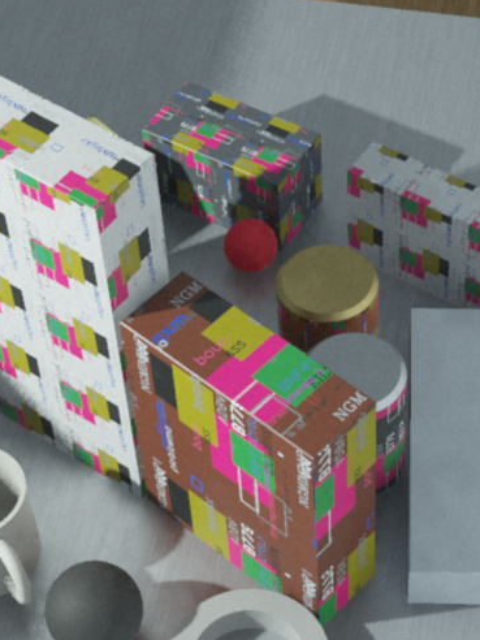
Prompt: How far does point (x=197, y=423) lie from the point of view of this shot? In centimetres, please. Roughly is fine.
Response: 118 cm

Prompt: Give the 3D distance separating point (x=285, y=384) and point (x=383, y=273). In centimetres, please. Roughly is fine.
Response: 34 cm

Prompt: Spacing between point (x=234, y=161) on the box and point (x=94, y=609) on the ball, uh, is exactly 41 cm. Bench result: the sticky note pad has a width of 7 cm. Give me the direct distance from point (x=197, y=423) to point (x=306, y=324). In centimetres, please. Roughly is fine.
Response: 15 cm

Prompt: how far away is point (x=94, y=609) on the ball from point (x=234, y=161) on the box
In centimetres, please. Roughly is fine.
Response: 41 cm

